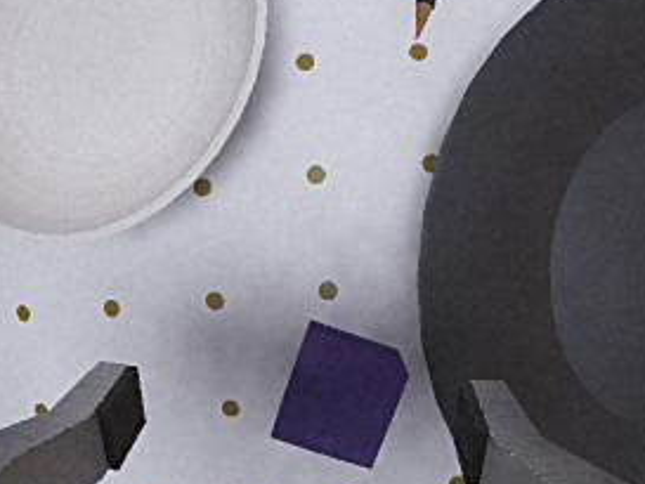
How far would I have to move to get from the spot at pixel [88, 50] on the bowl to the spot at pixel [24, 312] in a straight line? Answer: 108 mm
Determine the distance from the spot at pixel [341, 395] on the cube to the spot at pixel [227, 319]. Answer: 56 mm
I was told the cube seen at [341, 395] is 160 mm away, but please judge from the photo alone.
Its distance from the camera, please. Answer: 168 mm
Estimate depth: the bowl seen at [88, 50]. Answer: 195 mm
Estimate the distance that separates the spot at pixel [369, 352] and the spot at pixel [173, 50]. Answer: 129 mm
